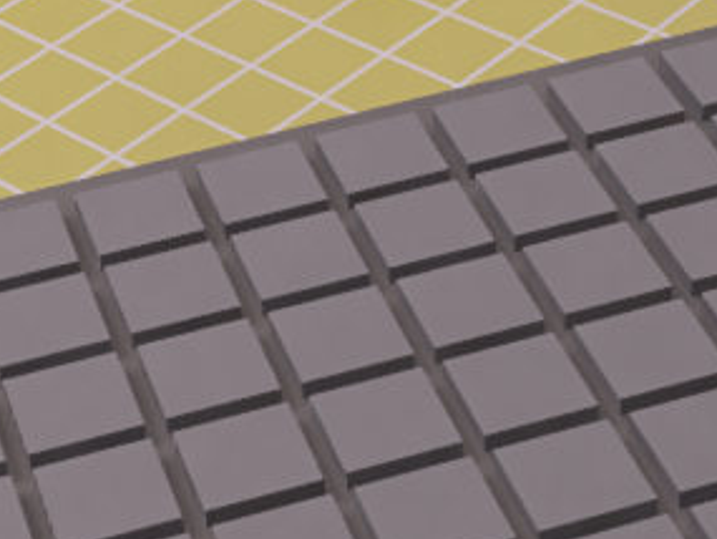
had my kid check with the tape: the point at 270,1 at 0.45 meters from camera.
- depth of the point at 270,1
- The stated value is 0.45 meters.
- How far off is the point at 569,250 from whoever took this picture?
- 0.361 meters.
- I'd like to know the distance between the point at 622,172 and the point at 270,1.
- It comes to 0.099 meters.
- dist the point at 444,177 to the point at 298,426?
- 0.06 meters
